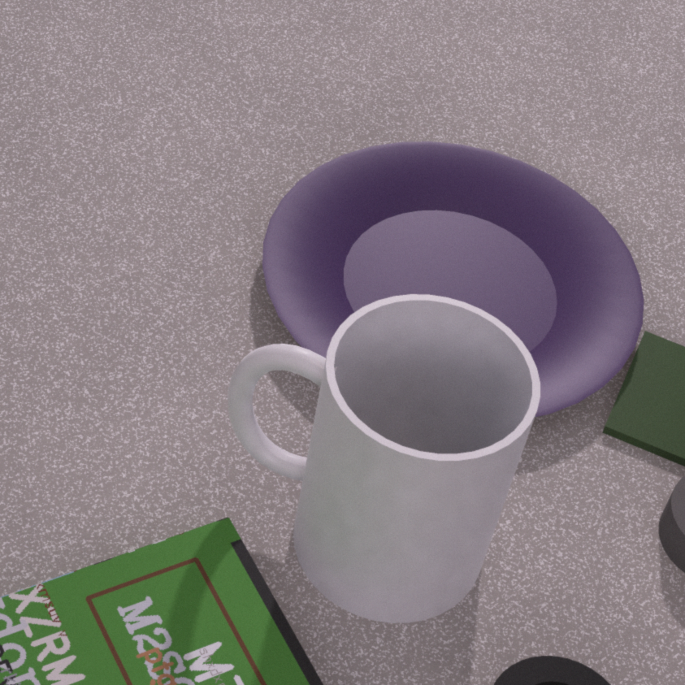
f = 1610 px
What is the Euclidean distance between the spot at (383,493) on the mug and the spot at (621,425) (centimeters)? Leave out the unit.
17.6
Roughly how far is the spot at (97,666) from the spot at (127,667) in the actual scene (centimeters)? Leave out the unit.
1.1
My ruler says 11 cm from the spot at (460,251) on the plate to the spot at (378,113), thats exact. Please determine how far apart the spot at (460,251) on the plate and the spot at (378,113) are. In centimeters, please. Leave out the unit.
11
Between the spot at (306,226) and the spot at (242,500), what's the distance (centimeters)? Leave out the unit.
15.9
